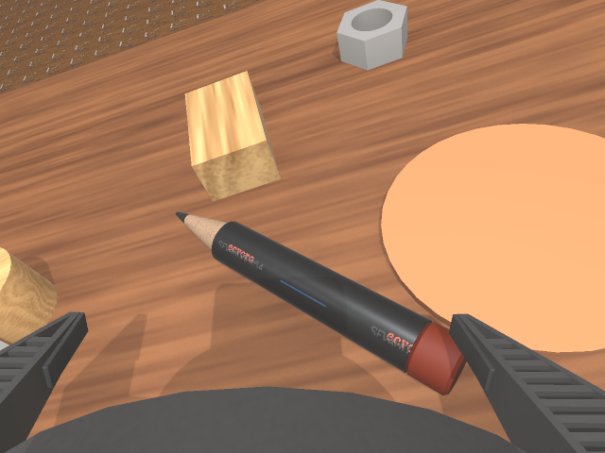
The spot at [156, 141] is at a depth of 22.9 cm.
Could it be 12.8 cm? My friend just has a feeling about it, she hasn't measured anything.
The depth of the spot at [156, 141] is 22.9 cm.
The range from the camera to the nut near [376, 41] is 21.2 cm.
